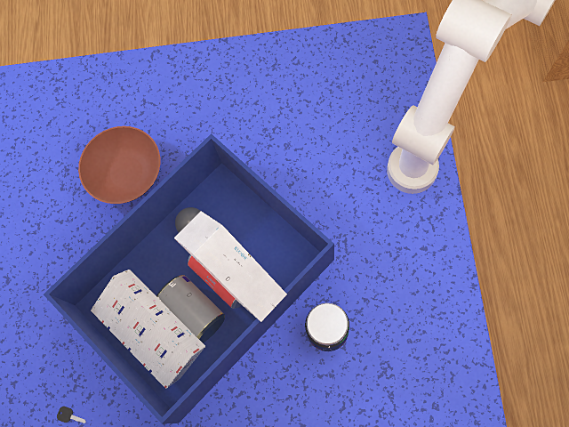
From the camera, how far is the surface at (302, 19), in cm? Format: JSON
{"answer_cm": 230}
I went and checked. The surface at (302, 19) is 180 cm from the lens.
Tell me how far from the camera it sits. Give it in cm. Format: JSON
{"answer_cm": 180}
